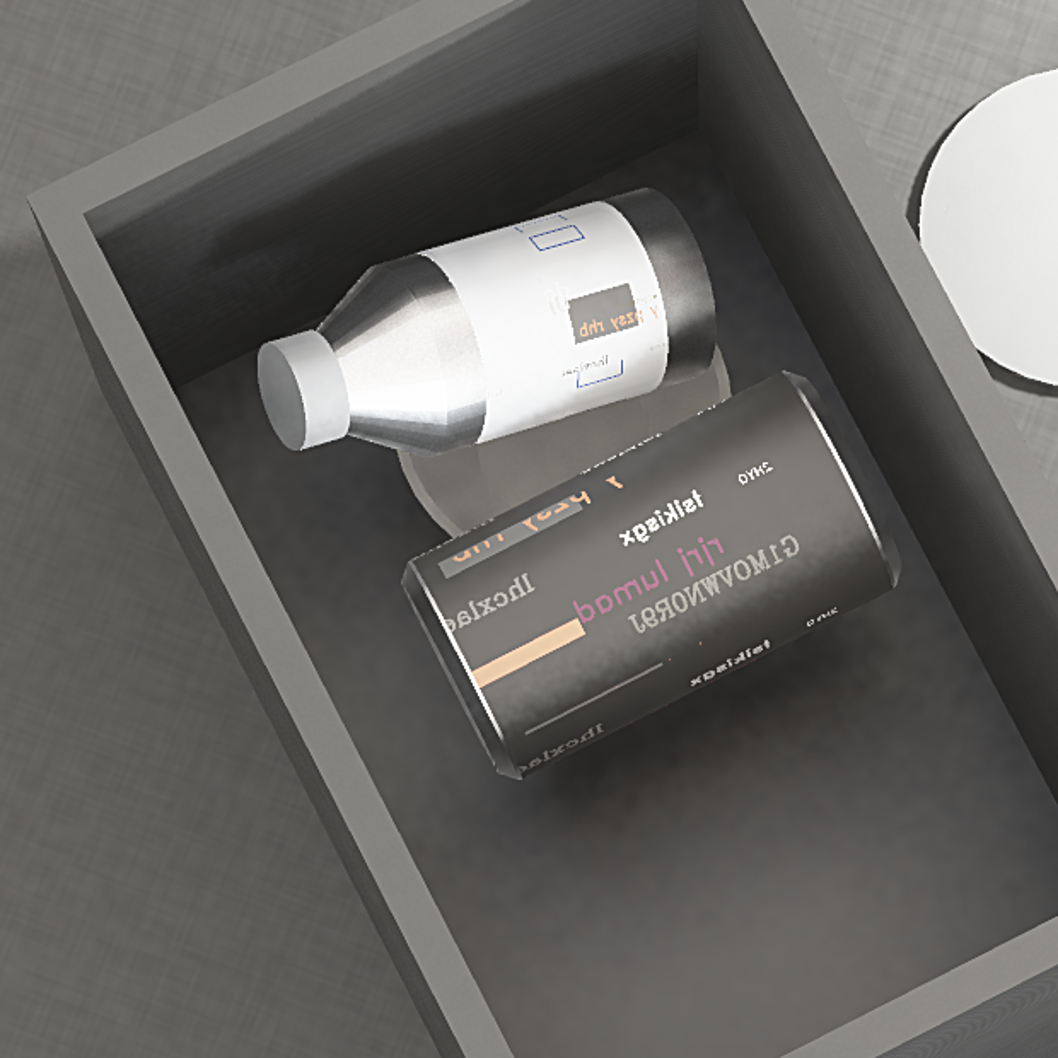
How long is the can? 0.12 meters.
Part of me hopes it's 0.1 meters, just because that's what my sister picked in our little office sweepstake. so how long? 0.12 meters.
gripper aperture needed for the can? 0.07 meters.
